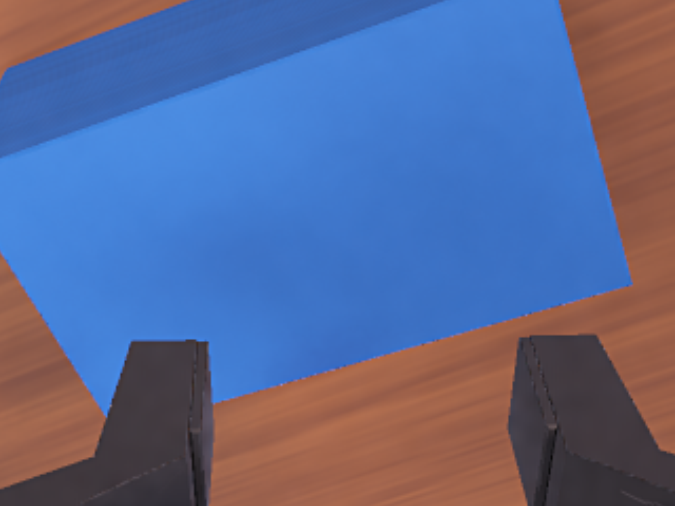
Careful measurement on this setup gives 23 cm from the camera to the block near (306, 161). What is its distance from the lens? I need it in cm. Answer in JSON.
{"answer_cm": 23}
